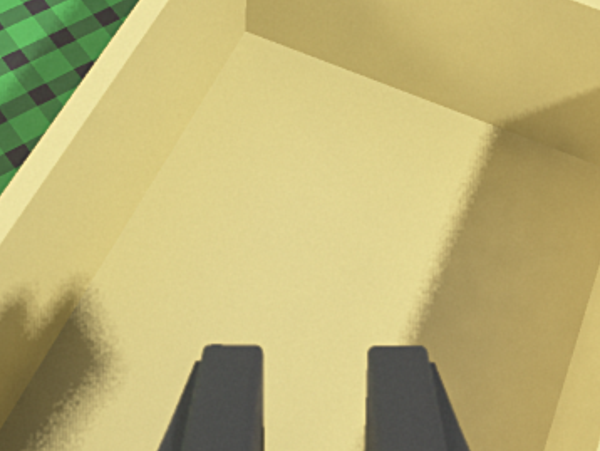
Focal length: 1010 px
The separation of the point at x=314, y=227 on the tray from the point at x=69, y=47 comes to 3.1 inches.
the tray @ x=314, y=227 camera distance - 8.9 inches.
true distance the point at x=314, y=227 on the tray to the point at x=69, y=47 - 3.1 inches.
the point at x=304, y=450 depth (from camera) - 8 inches.
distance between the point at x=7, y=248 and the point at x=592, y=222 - 5.2 inches.
